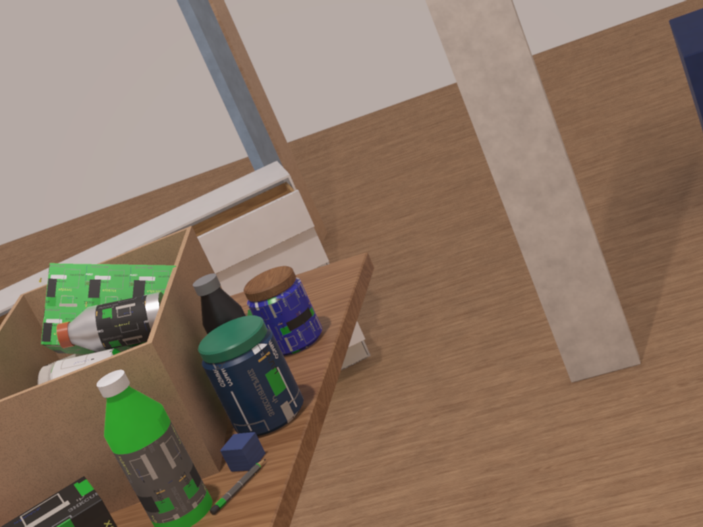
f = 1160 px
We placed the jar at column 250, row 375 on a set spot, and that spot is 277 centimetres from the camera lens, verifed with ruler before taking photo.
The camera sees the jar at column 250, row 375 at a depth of 277 centimetres.
